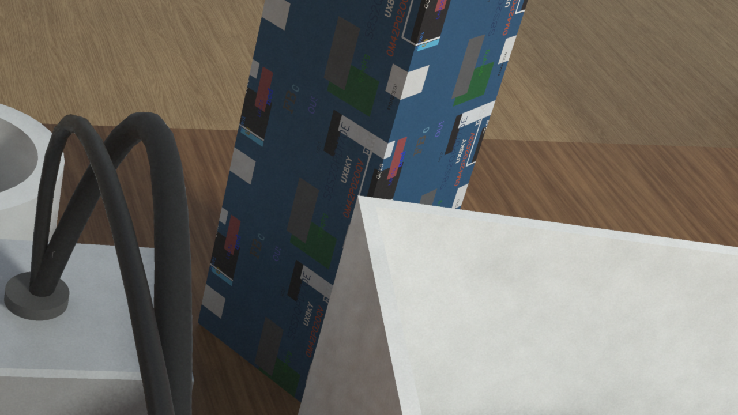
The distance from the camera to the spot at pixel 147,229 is 63.3cm.
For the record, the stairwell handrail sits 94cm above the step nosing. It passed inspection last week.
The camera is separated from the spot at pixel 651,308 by 51.2cm.
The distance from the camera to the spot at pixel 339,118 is 49cm.
